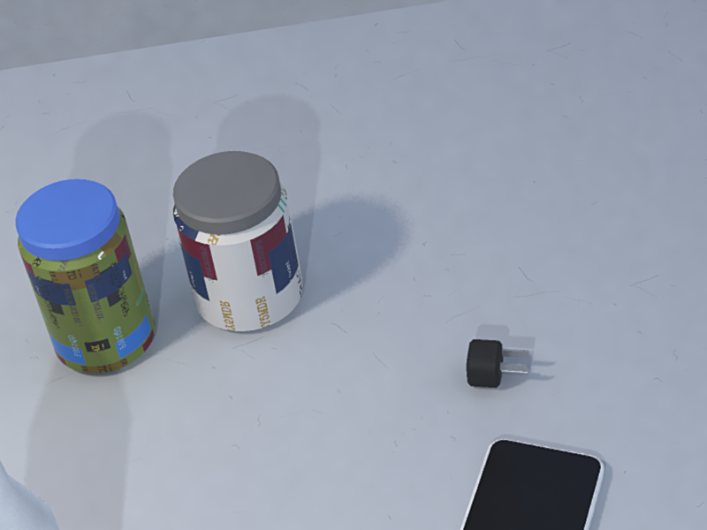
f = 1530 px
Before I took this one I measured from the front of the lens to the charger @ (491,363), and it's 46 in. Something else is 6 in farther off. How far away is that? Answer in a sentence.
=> Going by the figure you gave, it's 52 in.
